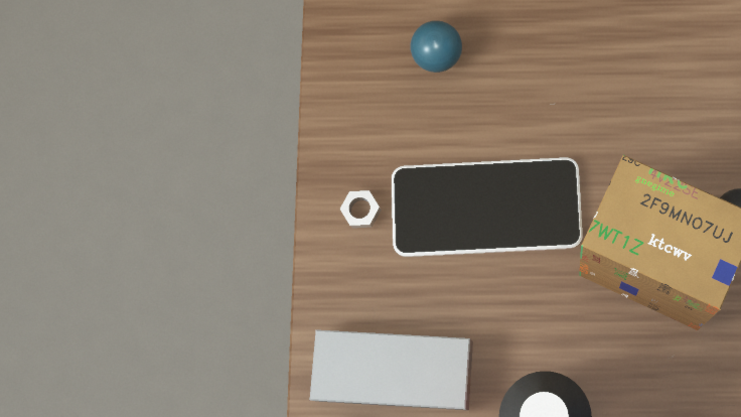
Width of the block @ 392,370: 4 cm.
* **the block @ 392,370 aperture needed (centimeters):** 4
